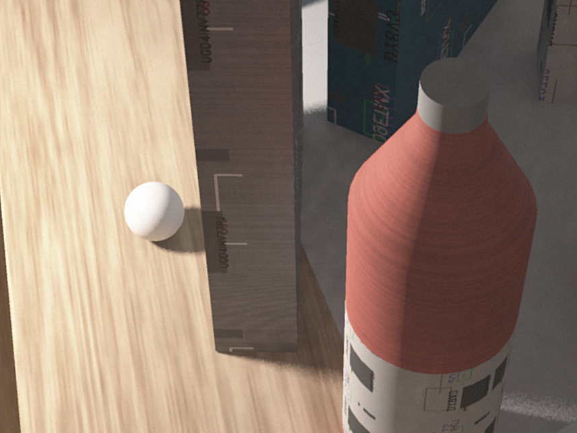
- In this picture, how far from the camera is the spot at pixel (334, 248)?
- ~913 mm.
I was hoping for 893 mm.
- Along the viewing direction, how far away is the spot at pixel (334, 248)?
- ~913 mm.
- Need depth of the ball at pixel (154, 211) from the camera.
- ~891 mm.
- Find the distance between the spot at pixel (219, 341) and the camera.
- ~851 mm.
